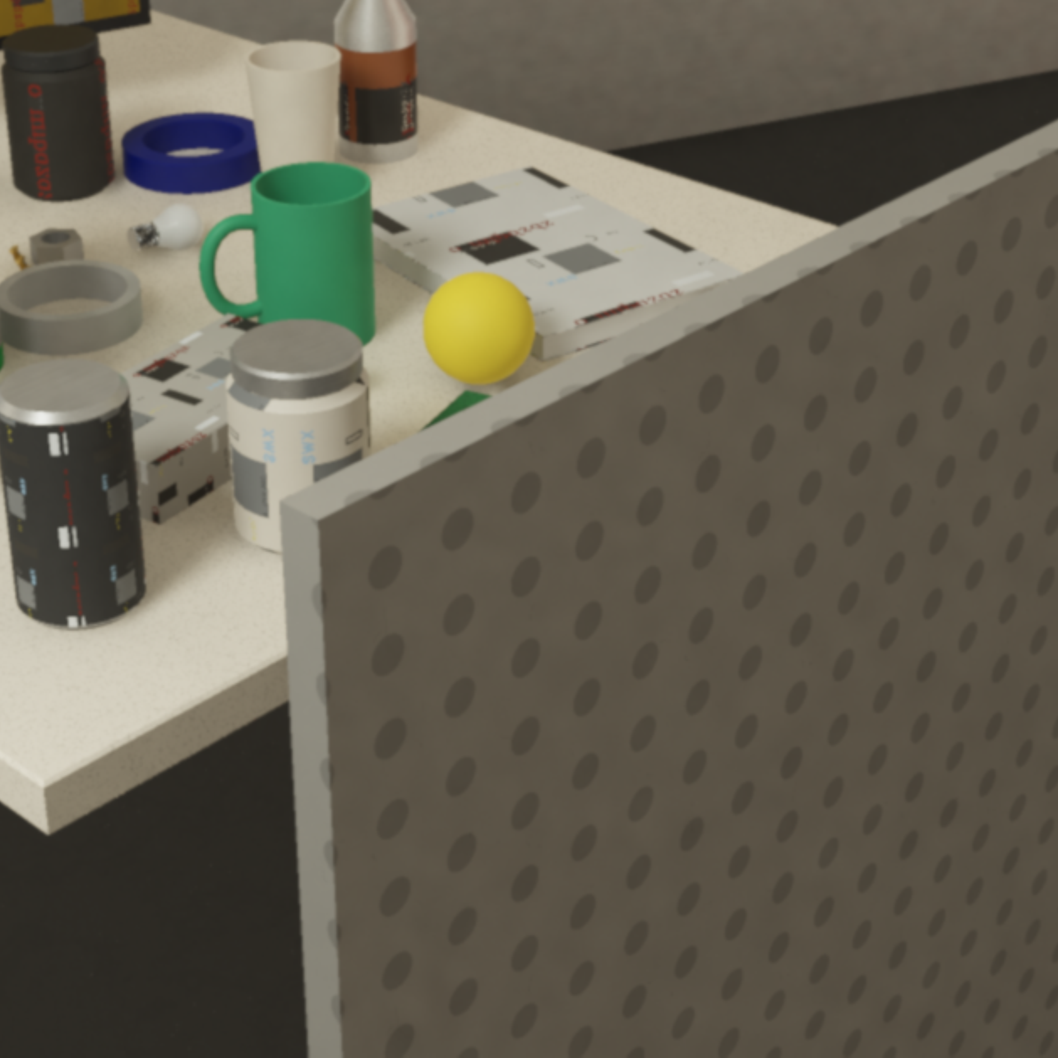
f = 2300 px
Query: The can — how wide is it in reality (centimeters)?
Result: 6.5
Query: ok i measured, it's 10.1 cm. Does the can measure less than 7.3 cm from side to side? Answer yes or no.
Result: No.
